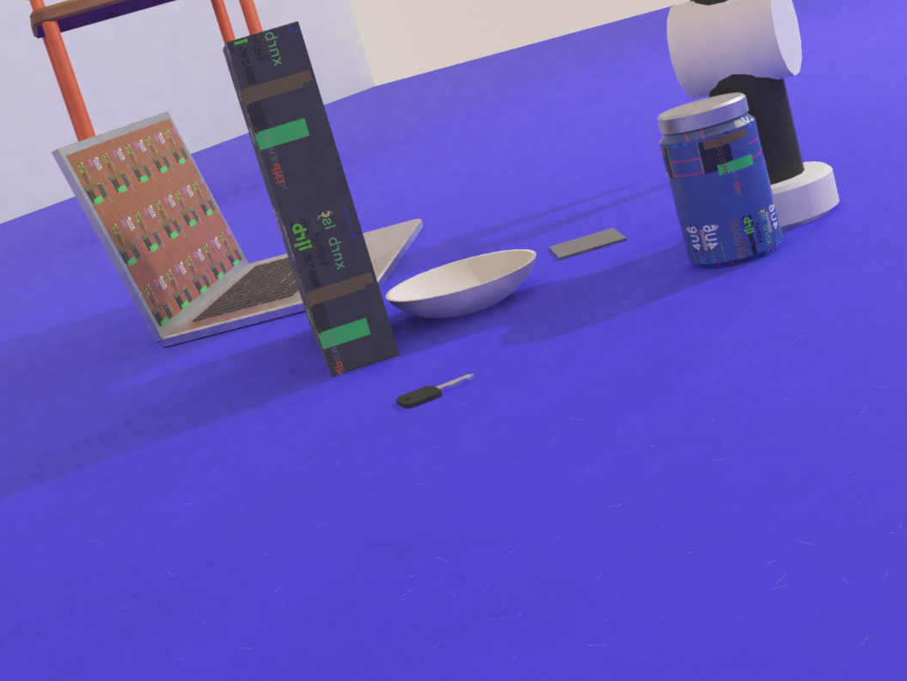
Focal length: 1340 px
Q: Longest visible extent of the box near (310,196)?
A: 262 mm.
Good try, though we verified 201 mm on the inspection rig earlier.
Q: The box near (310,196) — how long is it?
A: 201 mm.
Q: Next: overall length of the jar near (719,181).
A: 97 mm.
